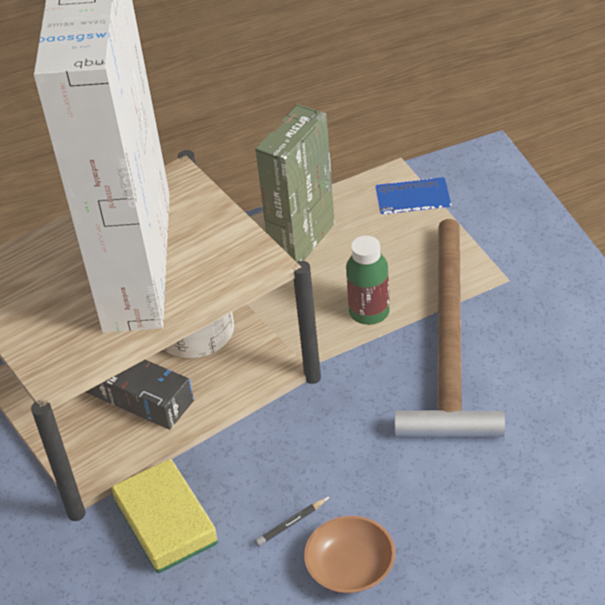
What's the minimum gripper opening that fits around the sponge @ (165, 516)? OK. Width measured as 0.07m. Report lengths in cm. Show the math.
Physical size: about 7.0 cm (given)
So the width is 7.0 cm.
